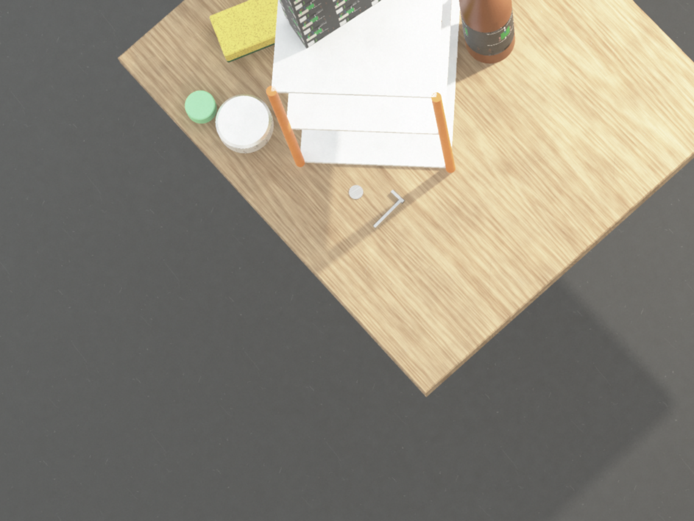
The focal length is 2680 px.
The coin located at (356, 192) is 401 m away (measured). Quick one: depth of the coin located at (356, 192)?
It looks closer to 401 centimeters, so I'd double-check that 401 m.

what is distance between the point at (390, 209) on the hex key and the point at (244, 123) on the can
approx. 26 centimeters

